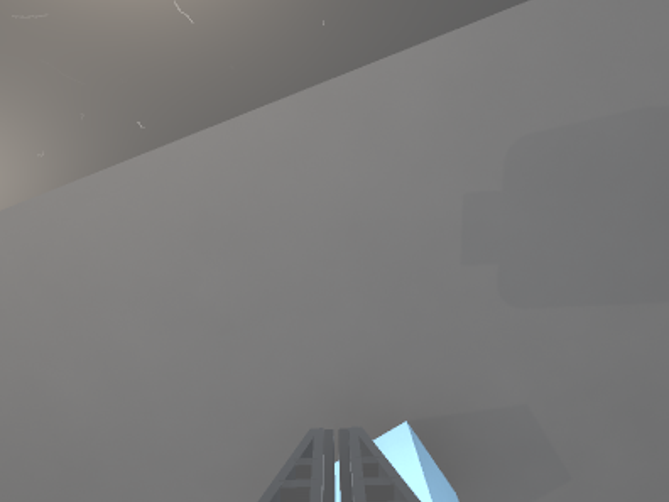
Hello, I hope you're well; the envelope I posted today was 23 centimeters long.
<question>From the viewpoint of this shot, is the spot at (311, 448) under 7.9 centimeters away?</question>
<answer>No</answer>
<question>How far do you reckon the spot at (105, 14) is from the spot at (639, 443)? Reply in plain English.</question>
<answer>Close to 24.7 centimeters.</answer>
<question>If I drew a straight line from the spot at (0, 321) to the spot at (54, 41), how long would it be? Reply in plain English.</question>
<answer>9.7 centimeters or so.</answer>
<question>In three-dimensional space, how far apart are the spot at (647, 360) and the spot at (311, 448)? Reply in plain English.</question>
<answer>Estimated: 16.6 centimeters.</answer>
